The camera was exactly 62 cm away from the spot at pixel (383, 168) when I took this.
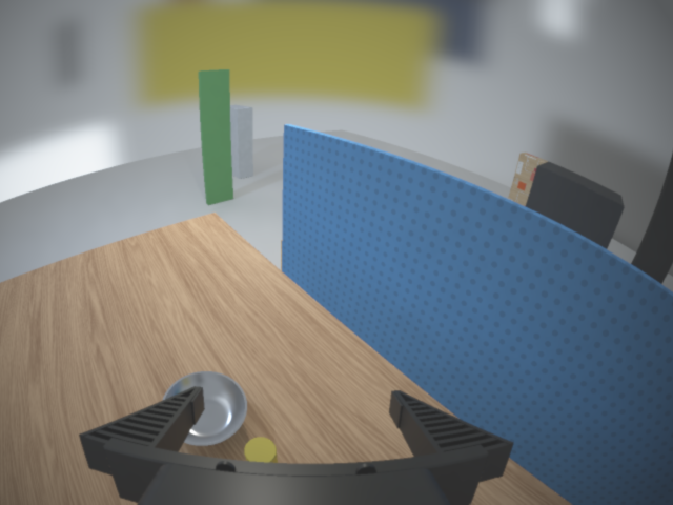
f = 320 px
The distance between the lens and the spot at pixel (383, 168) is 62 cm.
